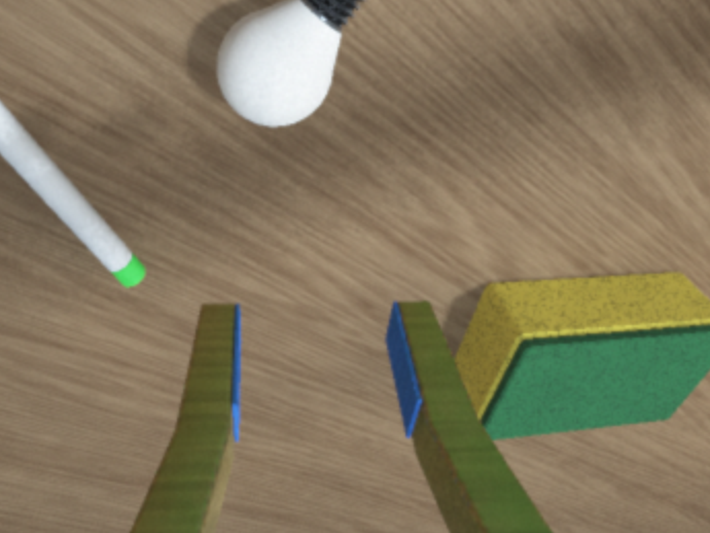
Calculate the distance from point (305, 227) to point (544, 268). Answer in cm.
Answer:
12.9
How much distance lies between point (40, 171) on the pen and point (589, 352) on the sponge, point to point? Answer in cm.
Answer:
24.3
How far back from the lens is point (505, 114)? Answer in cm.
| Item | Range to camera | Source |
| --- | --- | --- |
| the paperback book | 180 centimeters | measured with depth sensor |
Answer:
22.6
